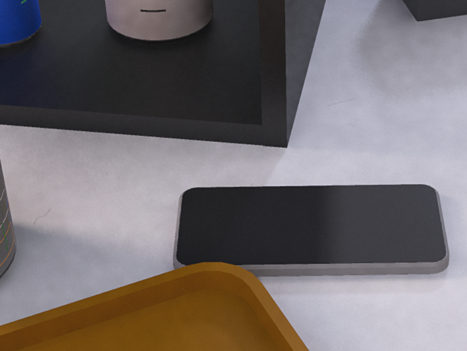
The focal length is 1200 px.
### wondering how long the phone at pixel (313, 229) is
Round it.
Around 15 cm, longest side.

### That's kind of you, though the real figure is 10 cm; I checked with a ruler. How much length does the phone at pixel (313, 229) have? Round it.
I'll go with the given 10 cm.

